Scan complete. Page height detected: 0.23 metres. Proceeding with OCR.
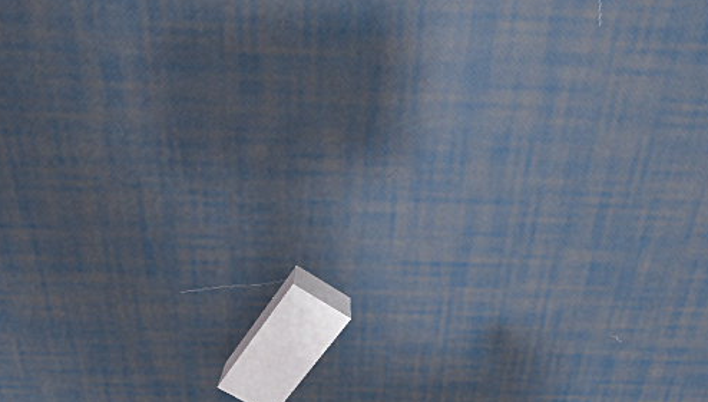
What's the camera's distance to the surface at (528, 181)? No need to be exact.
0.15 metres
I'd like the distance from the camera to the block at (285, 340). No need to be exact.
0.15 metres
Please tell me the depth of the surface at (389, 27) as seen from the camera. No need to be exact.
0.14 metres
